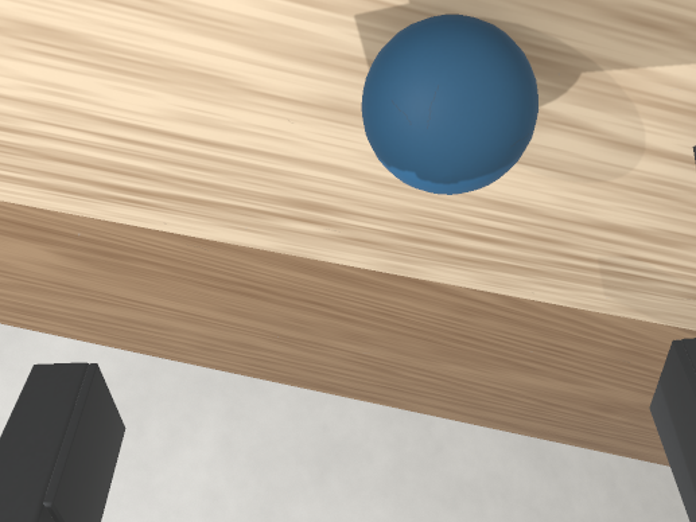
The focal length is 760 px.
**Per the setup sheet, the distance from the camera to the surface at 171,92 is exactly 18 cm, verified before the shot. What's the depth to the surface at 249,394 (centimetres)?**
approximately 54 cm

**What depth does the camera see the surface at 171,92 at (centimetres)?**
18 cm

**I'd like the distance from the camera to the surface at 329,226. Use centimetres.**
approximately 23 cm

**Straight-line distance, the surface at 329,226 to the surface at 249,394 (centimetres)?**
approximately 34 cm

